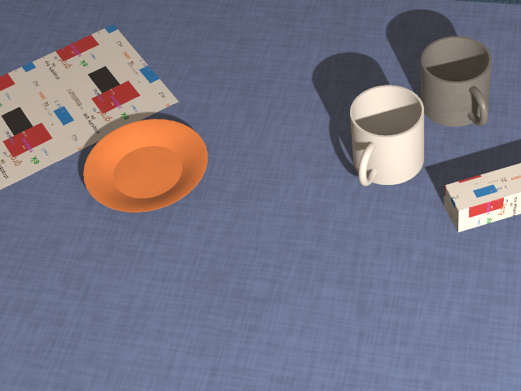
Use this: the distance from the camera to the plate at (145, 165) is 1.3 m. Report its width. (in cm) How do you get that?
Distance ≈ 130.0 cm (as stated)
Endpoints: (86, 185), (205, 145)
Span in pixels = sqrt((205 - 86)^2 + (185 - 145)^2) = 126 px
Focal length ≈ 1070 px
Physical span = distance * span in pixels / focal length = 130.0 * 126 / 1070 = 15.3 cm
